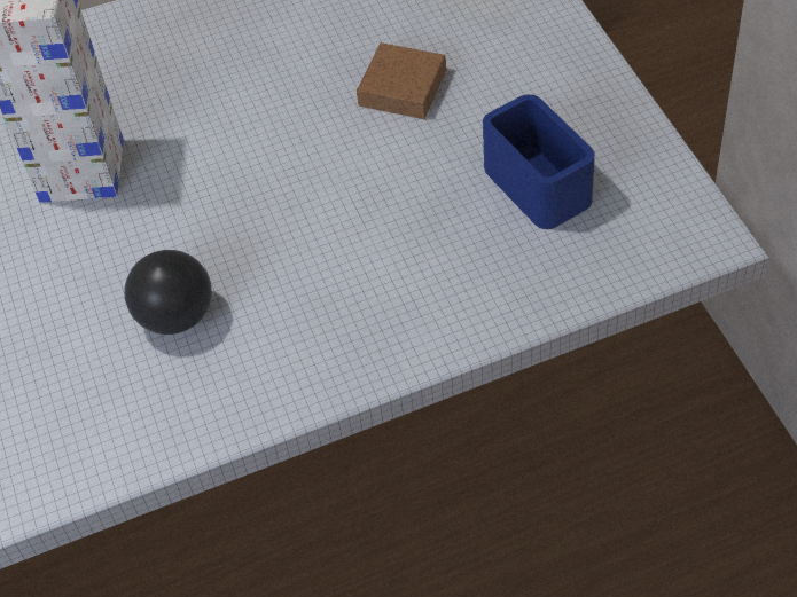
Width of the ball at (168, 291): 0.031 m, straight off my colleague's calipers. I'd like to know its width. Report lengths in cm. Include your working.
Actual size ≈ 3.1 cm, as given
There's nothing to calculate: the width is 3.1 cm.
